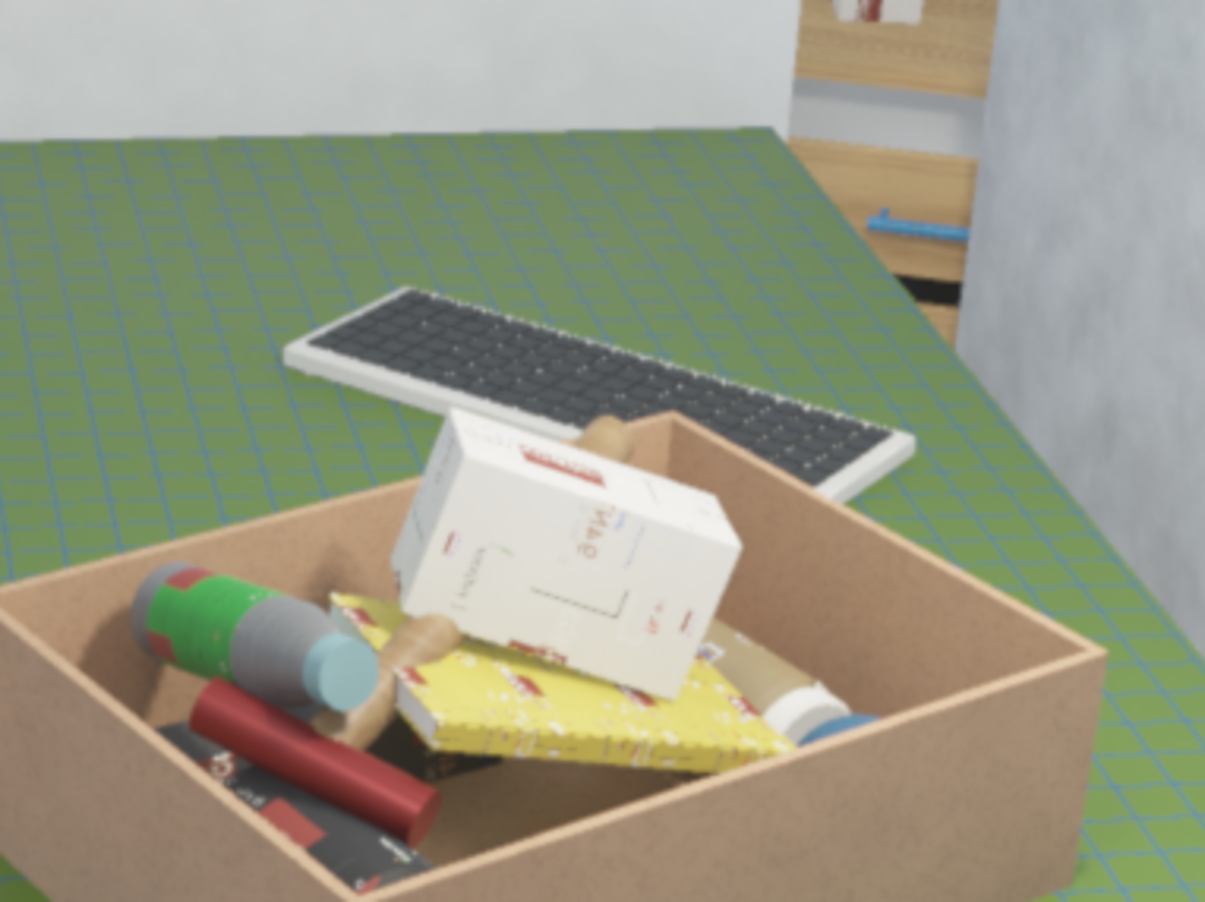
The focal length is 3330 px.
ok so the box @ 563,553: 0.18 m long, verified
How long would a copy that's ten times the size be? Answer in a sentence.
That comes to 1.8 m.
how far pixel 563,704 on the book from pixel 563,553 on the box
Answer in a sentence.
I get 0.08 m.
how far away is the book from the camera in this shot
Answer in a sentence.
The camera is 1.84 m from the book.
